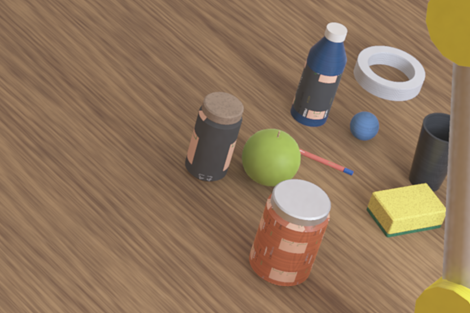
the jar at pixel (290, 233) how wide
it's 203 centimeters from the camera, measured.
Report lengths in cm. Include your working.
Depth = 203.0 cm (your figure)
Endpoints: (259, 222), (320, 242)
Size in pixels = √((320 - 259)² + (242 - 222)²) = 64 px
Focal length ≈ 1580 px
True size = depth × size in pixels / focal length = 203.0 × 64 / 1580 = 8.2 cm
